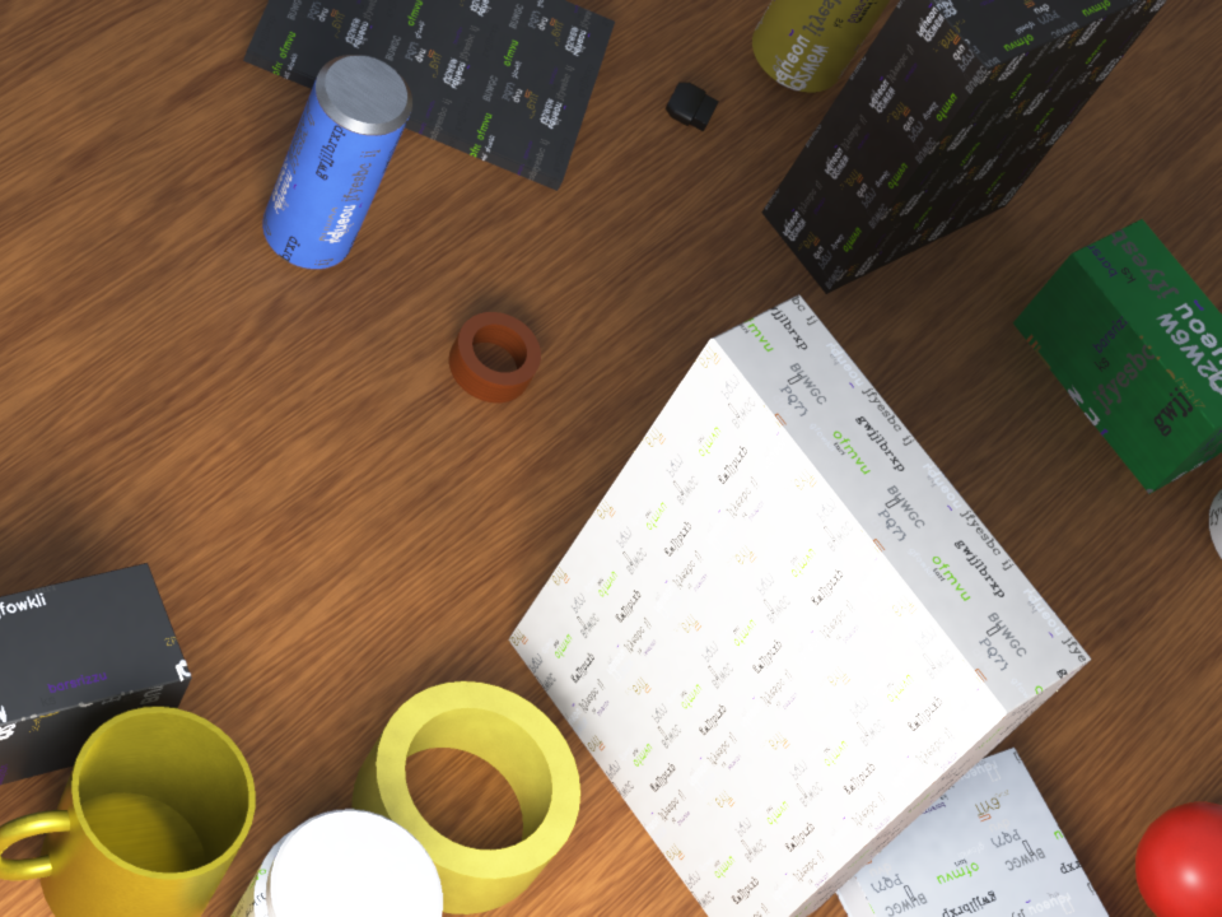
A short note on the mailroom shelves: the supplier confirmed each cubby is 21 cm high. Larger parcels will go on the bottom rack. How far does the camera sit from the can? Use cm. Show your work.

Real size: about 5.1 cm
Edges: (292, 143), (379, 181)
Size in the image = sqrt((379 - 292)^2 + (181 - 143)^2) = 95 px
Focal length: about 2640 px
Depth = focal length * real size / size in the image = 2640 * 5.1 / 95 = 141.7 cm
